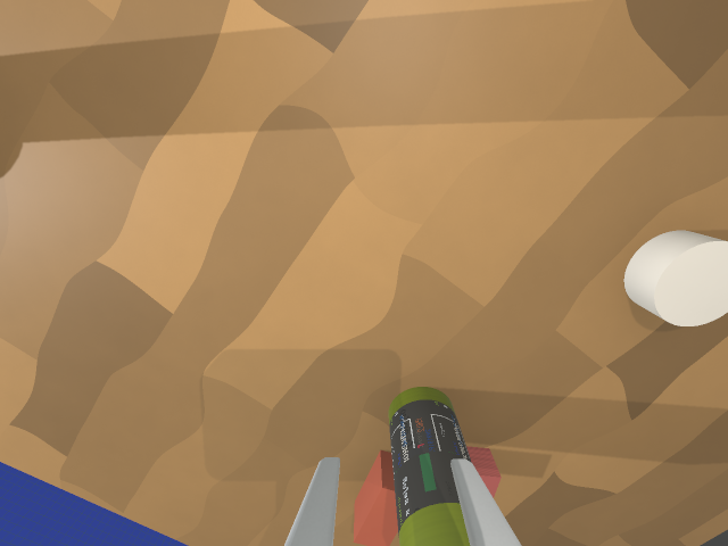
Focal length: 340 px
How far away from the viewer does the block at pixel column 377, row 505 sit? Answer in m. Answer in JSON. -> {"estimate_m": 0.271}
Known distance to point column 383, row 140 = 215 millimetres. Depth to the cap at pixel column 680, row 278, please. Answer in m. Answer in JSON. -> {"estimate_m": 0.217}
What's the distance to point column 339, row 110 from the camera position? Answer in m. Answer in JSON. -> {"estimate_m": 0.209}
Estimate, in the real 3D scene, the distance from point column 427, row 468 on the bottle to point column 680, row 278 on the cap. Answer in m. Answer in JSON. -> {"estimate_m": 0.202}
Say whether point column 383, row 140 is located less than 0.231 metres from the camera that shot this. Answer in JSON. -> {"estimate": true}
